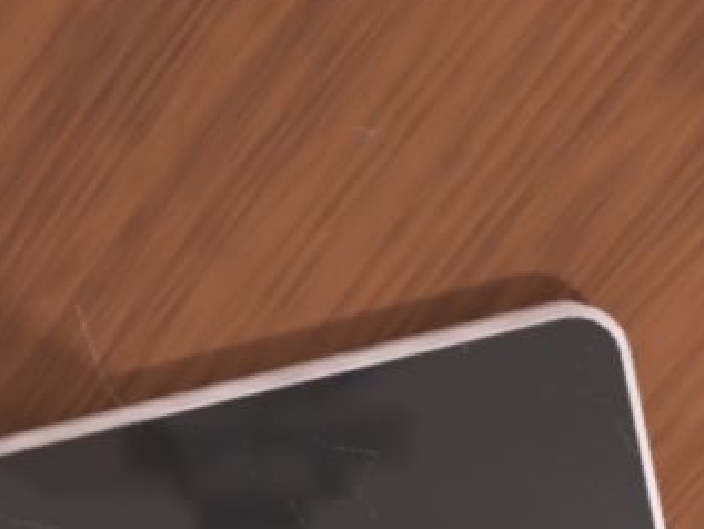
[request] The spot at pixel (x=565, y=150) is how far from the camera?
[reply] 6.2 inches.
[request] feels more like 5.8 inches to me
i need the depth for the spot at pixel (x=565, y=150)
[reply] 6.2 inches.
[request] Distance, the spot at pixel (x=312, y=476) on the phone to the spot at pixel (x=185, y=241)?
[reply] 1.9 inches.
